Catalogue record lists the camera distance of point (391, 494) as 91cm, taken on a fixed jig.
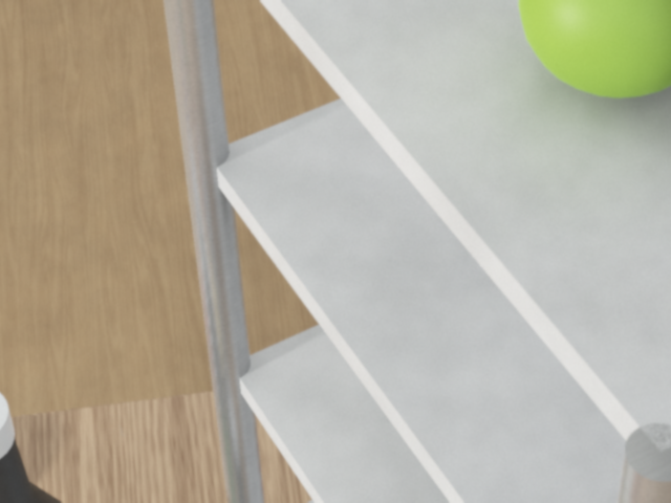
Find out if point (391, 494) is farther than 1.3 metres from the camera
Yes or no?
No.

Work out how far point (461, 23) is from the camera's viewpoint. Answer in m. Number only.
0.672

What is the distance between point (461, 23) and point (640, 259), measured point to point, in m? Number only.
0.127

